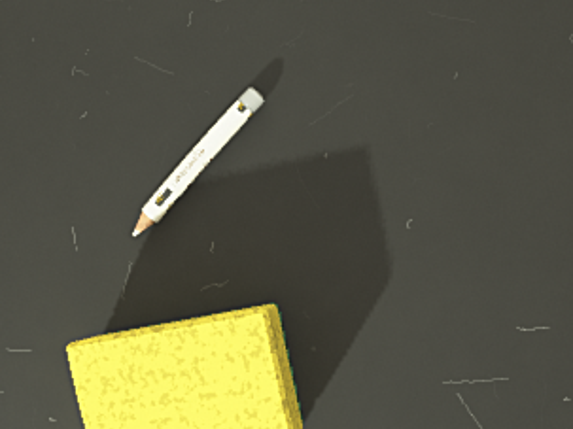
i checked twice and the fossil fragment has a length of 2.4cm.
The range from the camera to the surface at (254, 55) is 26.6cm.
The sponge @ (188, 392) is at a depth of 21.4cm.
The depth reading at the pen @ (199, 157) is 25.4cm.
